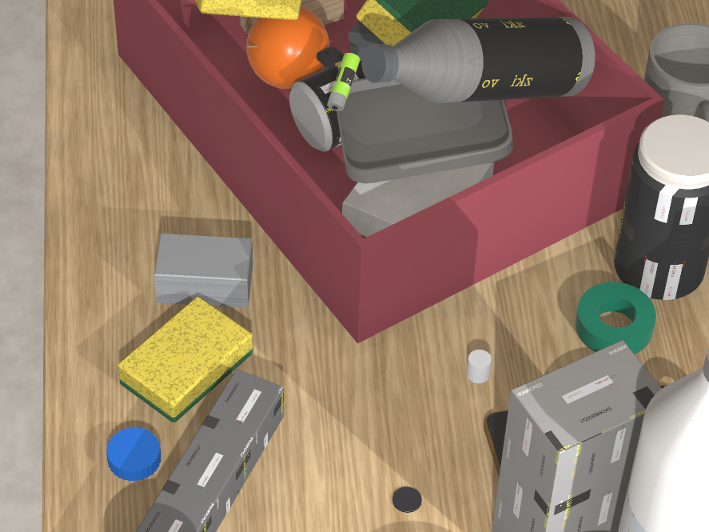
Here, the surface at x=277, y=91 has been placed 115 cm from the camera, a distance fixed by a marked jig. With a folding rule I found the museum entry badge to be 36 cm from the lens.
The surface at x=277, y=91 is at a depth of 115 cm.
